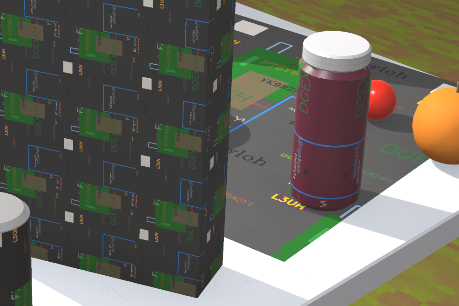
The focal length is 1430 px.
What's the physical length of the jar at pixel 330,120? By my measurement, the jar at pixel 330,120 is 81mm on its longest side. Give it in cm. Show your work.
Real span ~ 8.1 cm (as stated)
There's nothing to calculate: the length is 8.1 cm.
